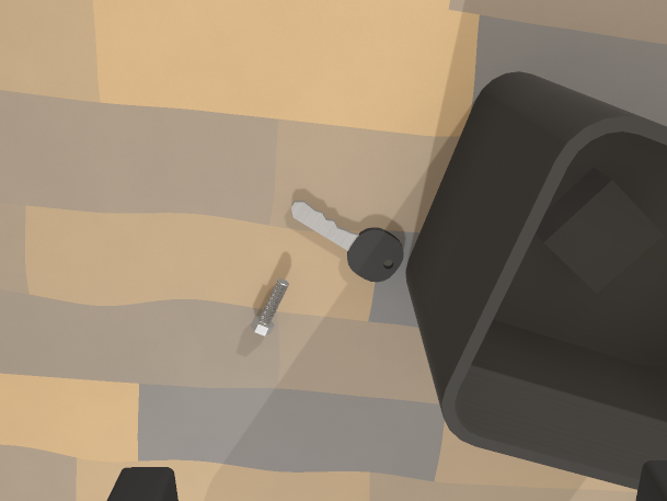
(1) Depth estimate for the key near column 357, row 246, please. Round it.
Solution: Approximately 25 centimetres.
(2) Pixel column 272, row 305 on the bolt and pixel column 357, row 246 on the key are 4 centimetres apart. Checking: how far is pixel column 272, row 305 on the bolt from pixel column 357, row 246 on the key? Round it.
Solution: It's 4 centimetres, as stated.
